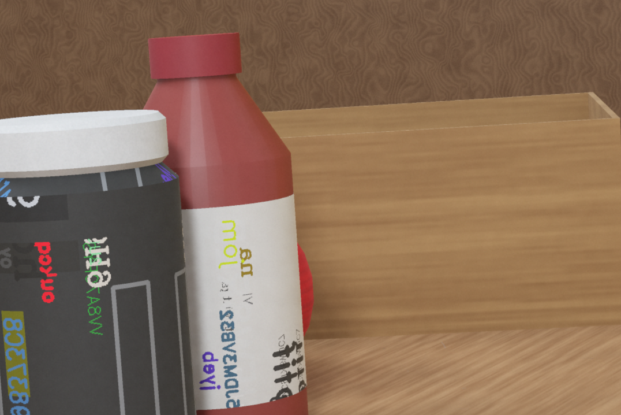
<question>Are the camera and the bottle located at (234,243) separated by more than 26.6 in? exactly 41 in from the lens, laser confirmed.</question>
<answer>yes</answer>
